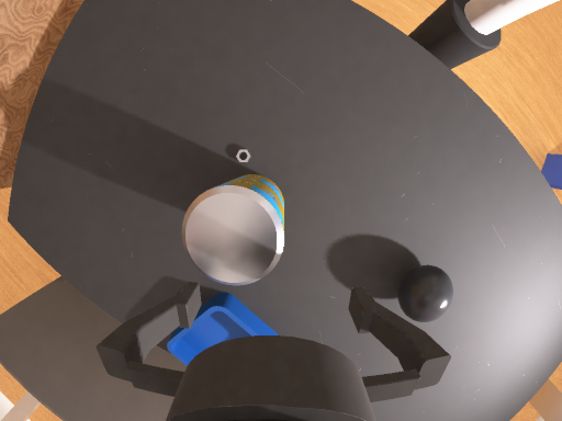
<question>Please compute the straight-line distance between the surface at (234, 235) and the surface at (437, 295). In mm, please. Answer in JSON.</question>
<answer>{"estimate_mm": 214}</answer>
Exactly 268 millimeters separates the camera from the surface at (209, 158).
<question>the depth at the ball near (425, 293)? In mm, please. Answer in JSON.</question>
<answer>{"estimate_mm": 233}</answer>
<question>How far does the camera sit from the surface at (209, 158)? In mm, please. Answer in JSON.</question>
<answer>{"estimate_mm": 268}</answer>
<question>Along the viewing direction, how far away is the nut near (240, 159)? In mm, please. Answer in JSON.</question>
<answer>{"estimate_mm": 261}</answer>
